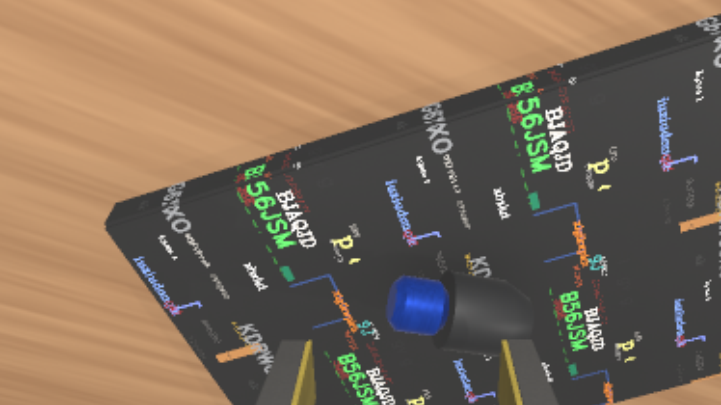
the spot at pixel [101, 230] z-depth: 17.2 cm
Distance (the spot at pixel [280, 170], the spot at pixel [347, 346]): 6.1 cm
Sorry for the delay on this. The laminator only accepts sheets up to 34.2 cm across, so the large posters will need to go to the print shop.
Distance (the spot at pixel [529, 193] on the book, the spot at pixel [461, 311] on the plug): 3.4 cm
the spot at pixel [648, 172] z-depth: 15.2 cm
